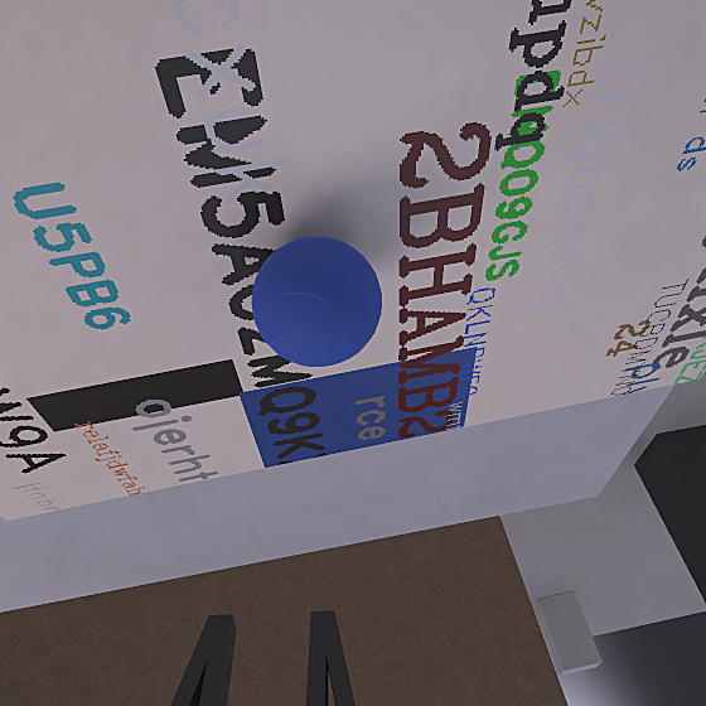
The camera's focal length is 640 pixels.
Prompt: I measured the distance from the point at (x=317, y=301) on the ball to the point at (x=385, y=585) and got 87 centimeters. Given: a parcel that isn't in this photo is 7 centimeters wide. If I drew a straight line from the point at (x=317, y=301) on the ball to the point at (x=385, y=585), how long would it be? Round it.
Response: 87 centimeters

